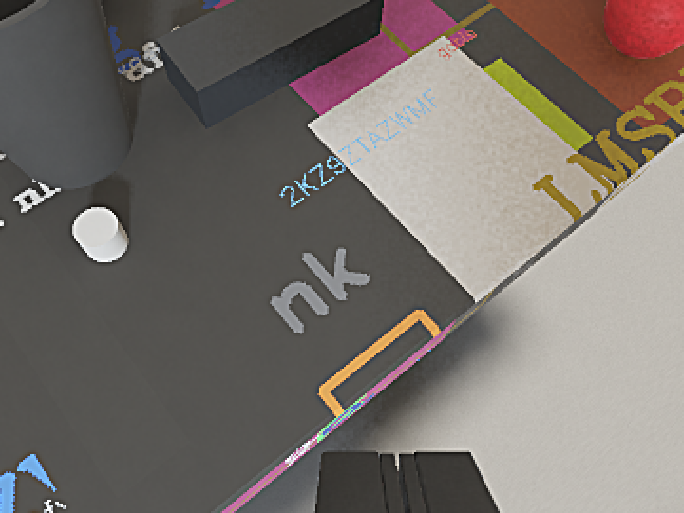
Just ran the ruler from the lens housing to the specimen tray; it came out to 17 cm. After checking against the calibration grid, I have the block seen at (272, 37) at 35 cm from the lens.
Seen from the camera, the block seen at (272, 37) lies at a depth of 35 cm.
